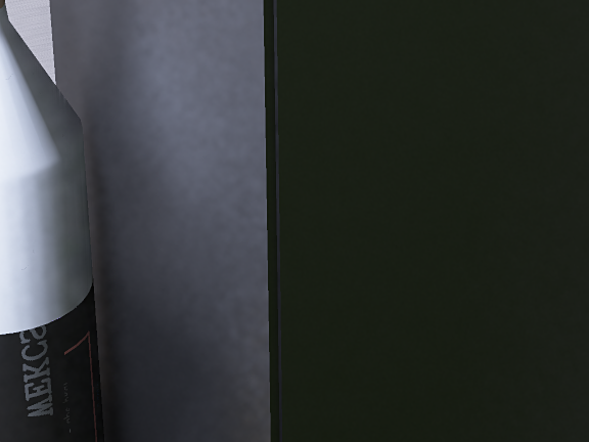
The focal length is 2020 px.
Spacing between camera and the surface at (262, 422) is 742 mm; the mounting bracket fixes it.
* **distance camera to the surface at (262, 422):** 742 mm.
